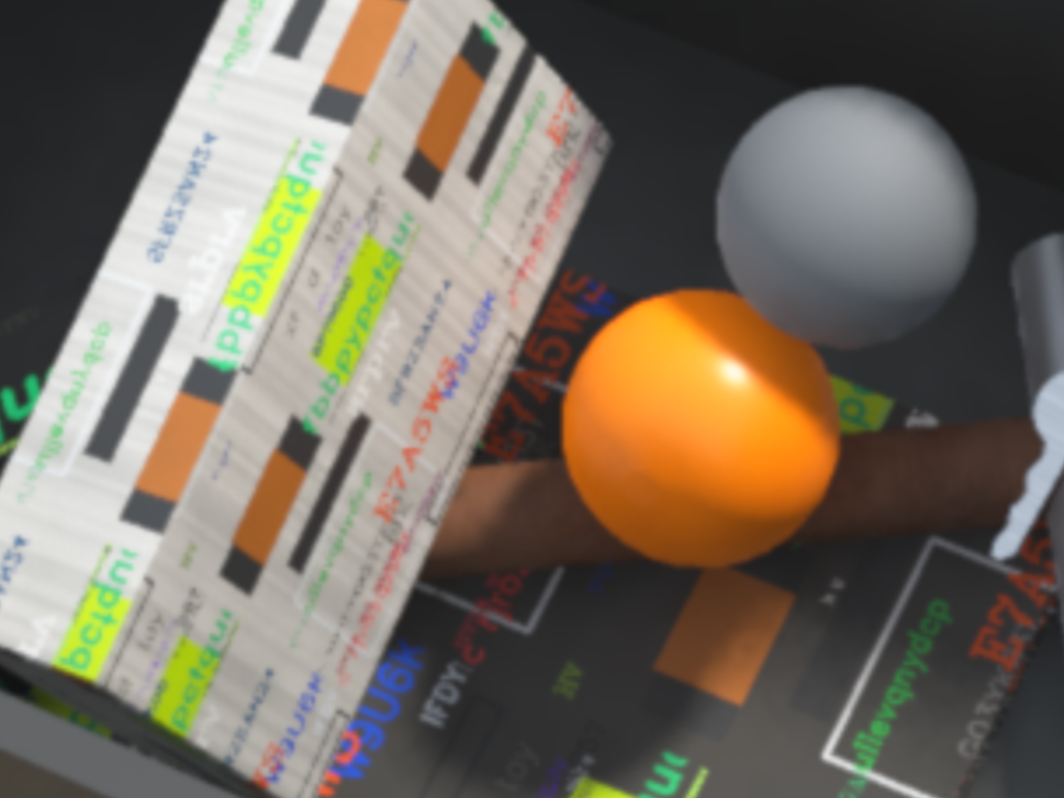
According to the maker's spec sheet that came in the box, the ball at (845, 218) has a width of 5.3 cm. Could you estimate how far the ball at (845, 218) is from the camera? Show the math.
True size ~ 5.3 cm (given)
Edge pixels: (719, 218), (974, 218)
Apparent size = 974 - 719 = 255 px
Focal length ~ 4400 px
Distance = focal length * true size / apparent size = 4400 * 5.3 / 255 = 91.5 cm
